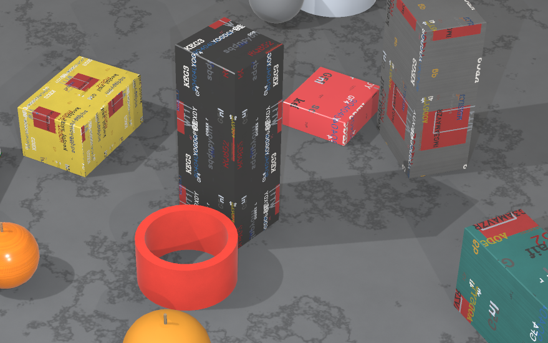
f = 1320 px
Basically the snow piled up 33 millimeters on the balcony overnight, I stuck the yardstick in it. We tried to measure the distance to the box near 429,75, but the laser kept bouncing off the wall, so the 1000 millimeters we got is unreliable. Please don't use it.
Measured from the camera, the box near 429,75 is 1281 millimeters away.
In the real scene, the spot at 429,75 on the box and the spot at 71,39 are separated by 480 millimeters, point to point.
